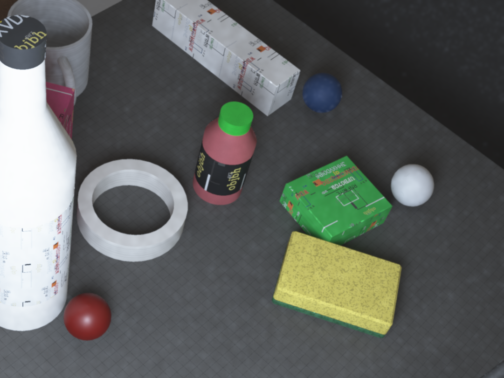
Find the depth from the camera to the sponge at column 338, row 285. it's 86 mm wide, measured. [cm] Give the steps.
Physical span = 8.6 cm (given)
Edges: (327, 320), (350, 249)
Apparent span = sqrt((350 - 327)^2 + (320 - 249)^2) = 75 px
Focal length ≈ 890 px
Depth = focal length * physical span / apparent span = 890 * 8.6 / 75 = 102.1 cm
